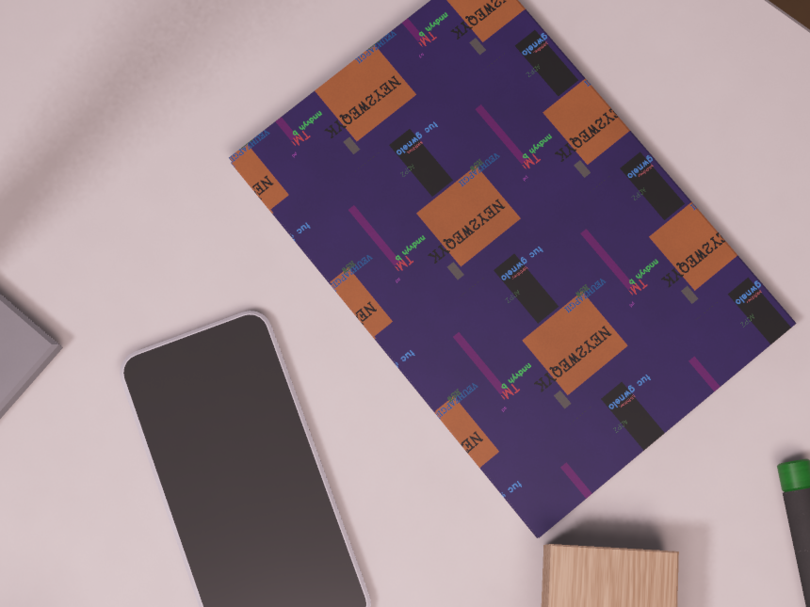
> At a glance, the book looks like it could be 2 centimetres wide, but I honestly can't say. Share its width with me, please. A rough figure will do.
15 centimetres
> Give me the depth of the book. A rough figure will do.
81 centimetres
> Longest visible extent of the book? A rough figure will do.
22 centimetres
